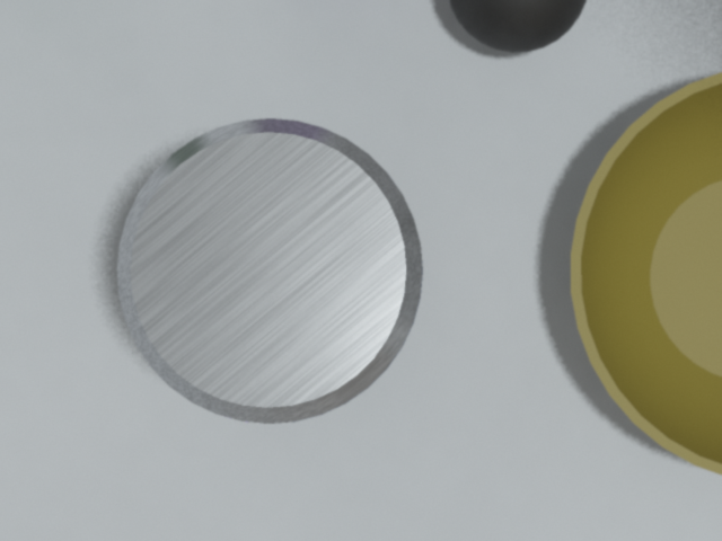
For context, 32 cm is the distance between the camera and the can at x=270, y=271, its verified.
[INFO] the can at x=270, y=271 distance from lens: 32 cm
